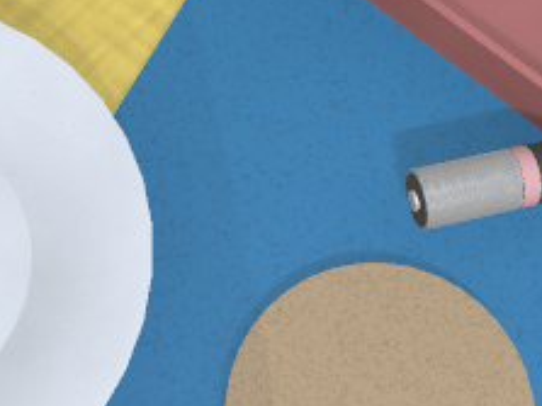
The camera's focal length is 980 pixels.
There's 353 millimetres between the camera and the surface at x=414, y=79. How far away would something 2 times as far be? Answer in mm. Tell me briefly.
It works out to 706 mm.
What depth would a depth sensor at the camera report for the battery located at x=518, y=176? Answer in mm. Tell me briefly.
It's 321 mm away.
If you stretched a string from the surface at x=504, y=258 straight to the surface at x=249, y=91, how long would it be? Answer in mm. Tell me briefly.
Straight line: 106 mm.
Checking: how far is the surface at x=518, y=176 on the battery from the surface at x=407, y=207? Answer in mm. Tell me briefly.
It comes to 39 mm.
